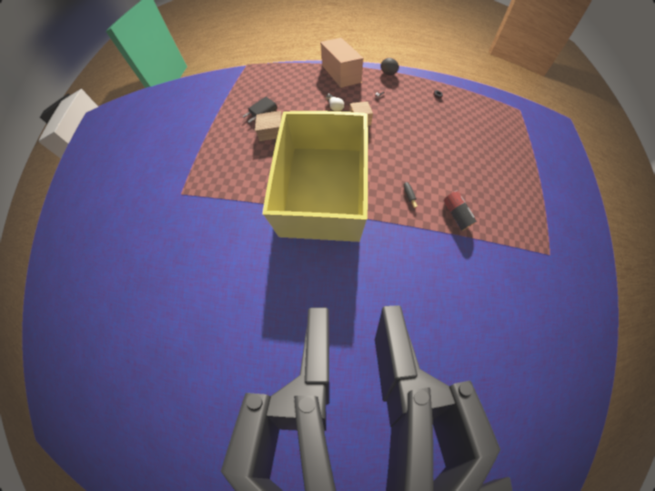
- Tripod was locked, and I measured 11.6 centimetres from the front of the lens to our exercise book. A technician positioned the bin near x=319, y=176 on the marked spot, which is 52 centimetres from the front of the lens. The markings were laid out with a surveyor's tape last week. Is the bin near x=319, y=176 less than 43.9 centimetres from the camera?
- no
